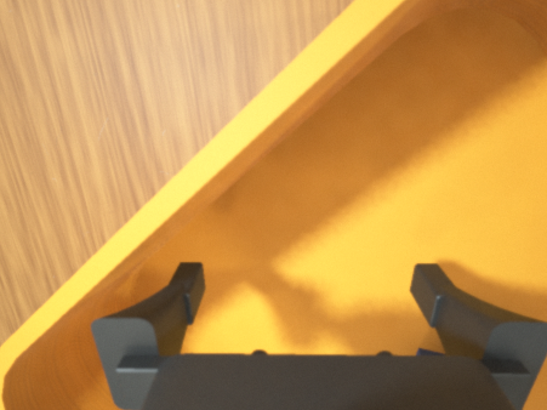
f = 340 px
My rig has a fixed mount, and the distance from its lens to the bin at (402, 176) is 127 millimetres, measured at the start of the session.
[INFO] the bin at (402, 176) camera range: 127 millimetres
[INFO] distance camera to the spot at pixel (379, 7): 55 millimetres
